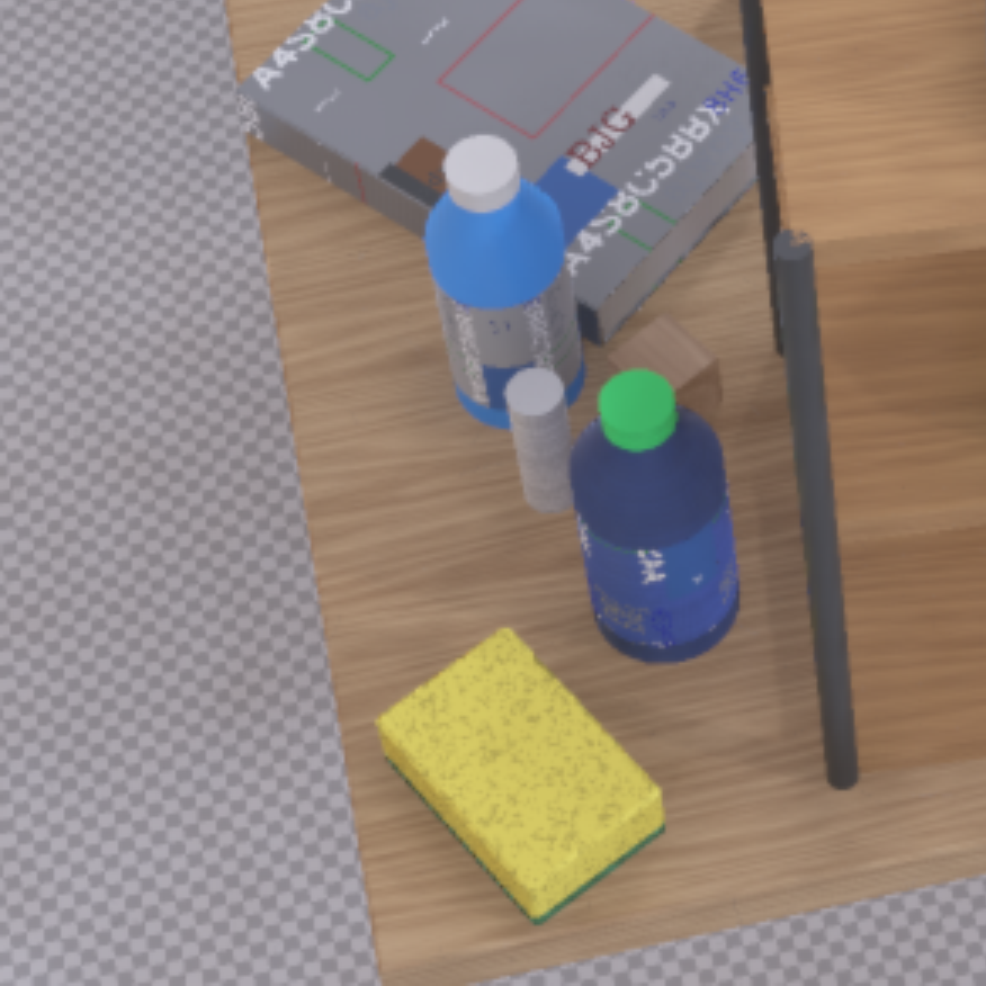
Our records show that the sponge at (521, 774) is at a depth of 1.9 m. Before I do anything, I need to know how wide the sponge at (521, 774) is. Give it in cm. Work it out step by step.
Distance from the camera ~ 190.0 cm, as given
Endpoints: (453, 835), (589, 714)
Apparent size = sqrt((589 - 453)**2 + (835 - 714)**2) = 182 px
Focal length ~ 4440 px
Real size = distance from the camera * apparent size / focal length = 190.0 * 182 / 4440 = 7.8 cm
